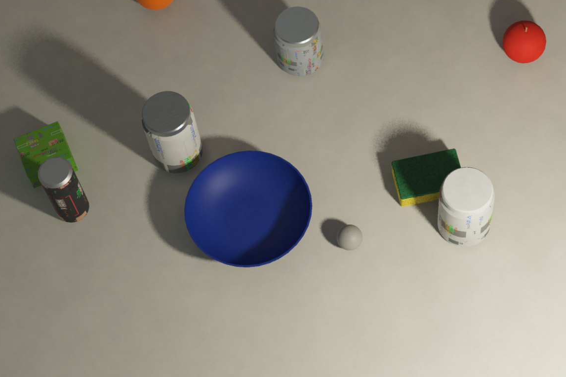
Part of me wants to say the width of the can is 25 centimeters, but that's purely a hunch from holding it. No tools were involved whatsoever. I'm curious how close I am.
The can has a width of 5 centimeters.
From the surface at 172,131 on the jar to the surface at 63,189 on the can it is 18 centimeters.
